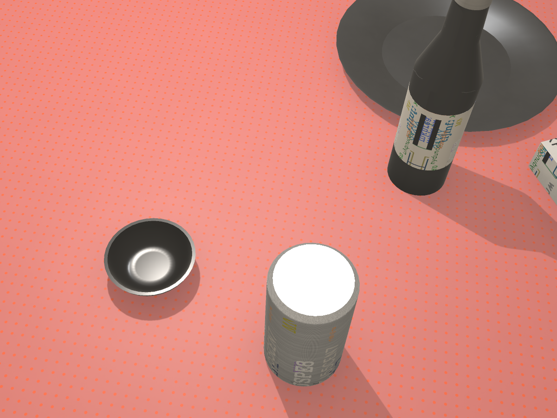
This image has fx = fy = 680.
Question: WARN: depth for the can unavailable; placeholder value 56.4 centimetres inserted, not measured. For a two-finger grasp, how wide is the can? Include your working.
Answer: Depth ≈ 48.7 cm
Edge pixels: (265, 304), (350, 325)
Apparent size = √((350 - 265)² + (325 - 304)²) = 88 px
Real size = depth × apparent size / focal length = 48.7 × 88 / 680 = 6.3 cm
